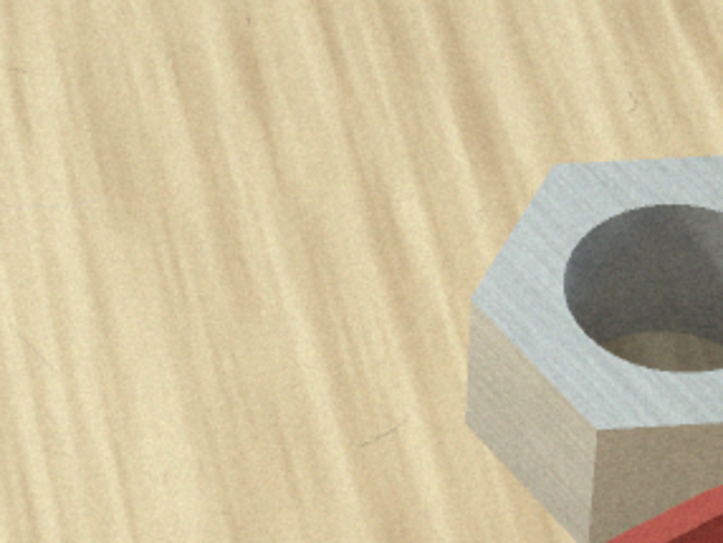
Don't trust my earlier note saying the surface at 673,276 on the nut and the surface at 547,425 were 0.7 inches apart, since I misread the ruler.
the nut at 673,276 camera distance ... 16.2 inches
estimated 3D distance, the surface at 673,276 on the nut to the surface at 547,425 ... 1.2 inches
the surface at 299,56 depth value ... 17.7 inches
